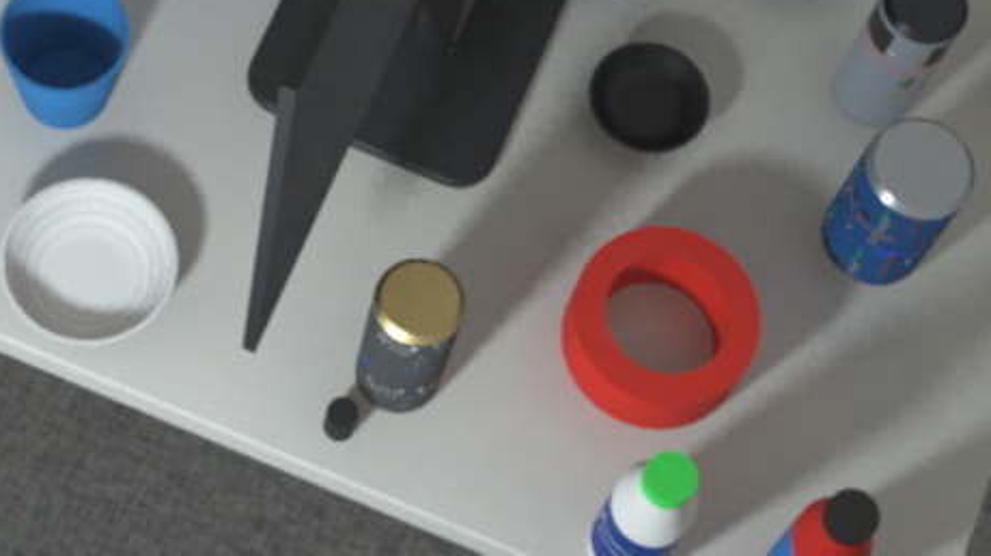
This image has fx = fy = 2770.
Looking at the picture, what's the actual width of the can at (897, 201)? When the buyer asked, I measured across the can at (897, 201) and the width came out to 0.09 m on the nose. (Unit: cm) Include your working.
True size ≈ 9.0 cm (your figure)
So the width is 9.0 cm.
